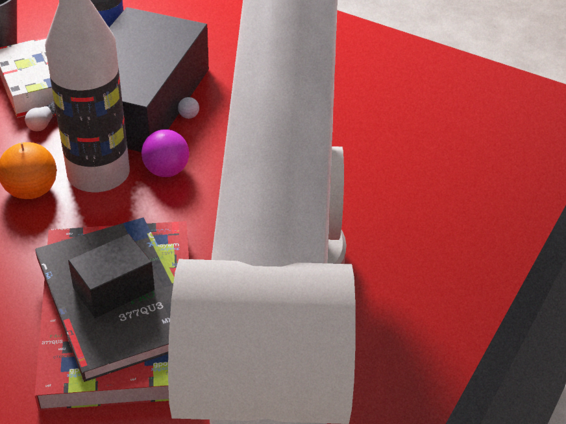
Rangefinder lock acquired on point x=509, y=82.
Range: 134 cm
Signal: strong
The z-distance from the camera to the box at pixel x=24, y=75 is 127 cm.
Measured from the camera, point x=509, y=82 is 134 cm away.
